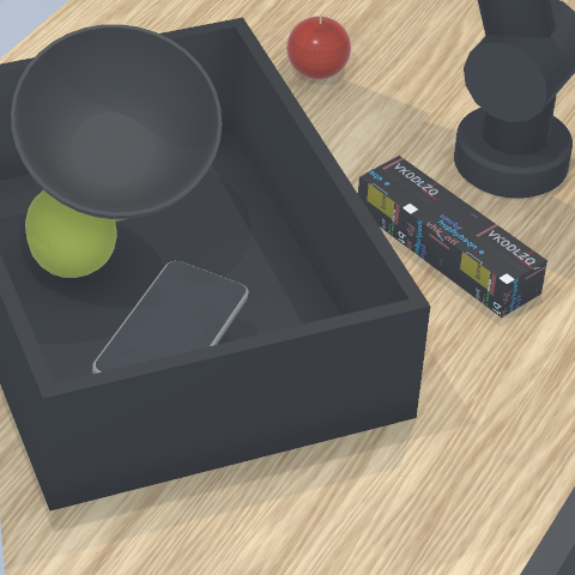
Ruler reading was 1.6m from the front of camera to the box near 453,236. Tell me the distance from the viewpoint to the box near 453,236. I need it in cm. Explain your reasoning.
Depth: about 160.0 cm (from the question)
So the depth is 160.0 cm.
